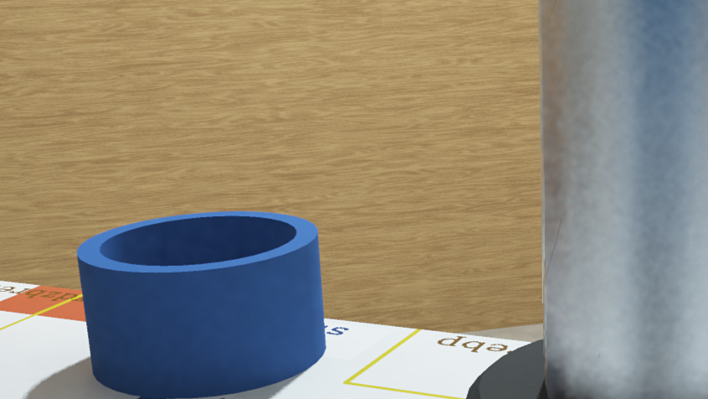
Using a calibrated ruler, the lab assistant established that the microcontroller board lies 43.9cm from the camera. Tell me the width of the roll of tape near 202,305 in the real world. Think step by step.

Distance from the camera: about 43.6 cm
Endpoints: (84, 315), (321, 295)
Apparent span = sqrt((321 - 84)^2 + (315 - 295)^2) = 238 px
Focal length: about 1140 px
Real span = distance from the camera * apparent span / focal length = 43.6 * 238 / 1140 = 9.1 cm
